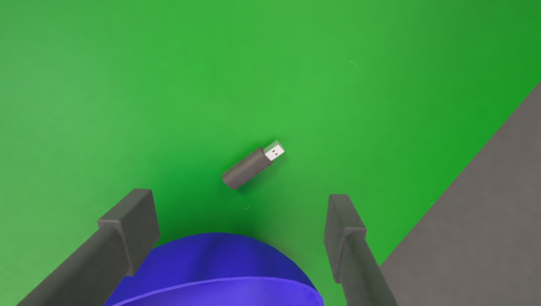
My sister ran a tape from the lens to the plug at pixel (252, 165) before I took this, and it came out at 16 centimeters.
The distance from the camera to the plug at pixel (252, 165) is 16 centimeters.
